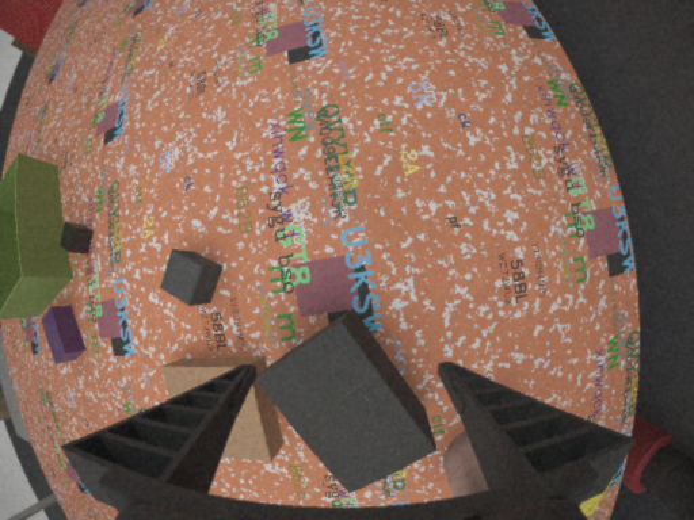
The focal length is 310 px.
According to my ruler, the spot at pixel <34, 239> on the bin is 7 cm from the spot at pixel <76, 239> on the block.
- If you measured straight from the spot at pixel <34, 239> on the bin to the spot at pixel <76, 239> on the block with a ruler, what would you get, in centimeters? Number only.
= 7
